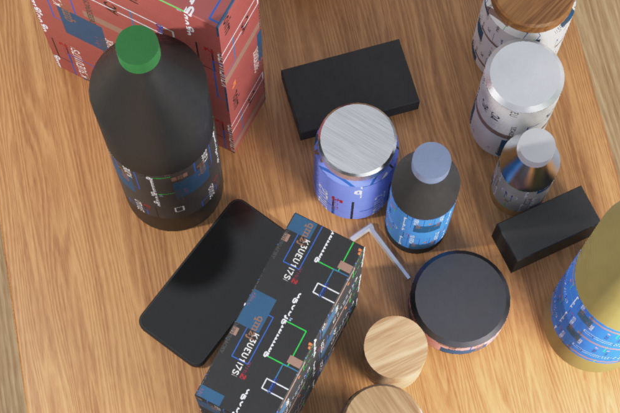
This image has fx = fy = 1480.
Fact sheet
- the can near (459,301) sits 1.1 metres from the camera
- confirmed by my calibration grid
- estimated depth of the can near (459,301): 1.1 metres.
